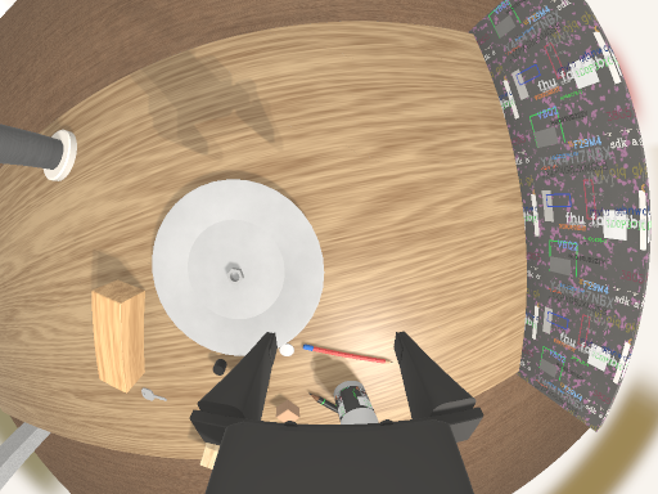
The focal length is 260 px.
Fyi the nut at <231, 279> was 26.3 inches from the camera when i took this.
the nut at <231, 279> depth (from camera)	26.3 inches
